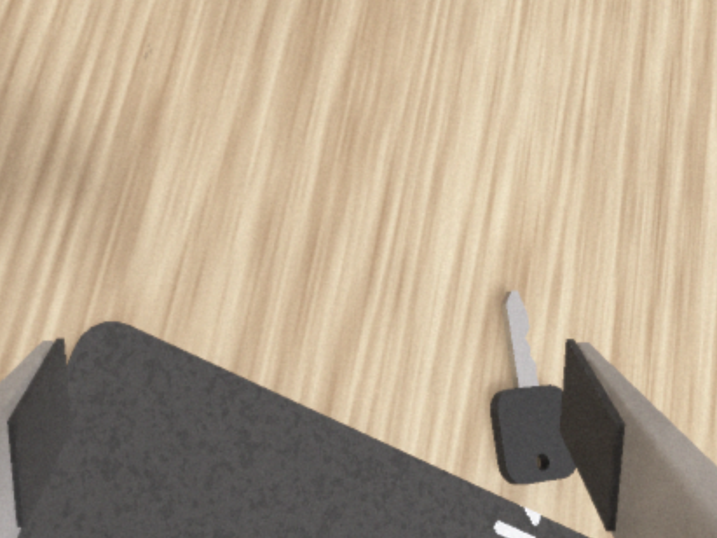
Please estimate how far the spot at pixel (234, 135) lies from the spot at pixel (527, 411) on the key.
0.095 m.
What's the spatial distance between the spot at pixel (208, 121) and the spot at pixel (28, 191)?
0.043 m.
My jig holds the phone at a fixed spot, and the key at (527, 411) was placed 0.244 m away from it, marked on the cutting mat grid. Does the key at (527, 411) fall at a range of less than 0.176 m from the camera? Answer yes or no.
No.
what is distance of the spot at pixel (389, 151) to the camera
0.241 m.
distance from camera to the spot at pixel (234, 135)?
0.22 m.
